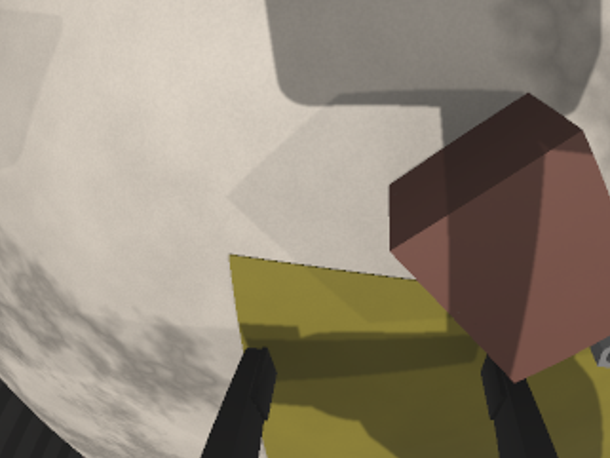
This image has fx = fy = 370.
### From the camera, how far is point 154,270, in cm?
11 centimeters

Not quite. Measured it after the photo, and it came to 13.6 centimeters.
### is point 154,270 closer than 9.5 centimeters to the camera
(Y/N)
N

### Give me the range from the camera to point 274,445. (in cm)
21 centimeters

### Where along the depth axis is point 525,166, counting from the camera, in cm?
5.8 centimeters

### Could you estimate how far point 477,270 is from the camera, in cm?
7.2 centimeters

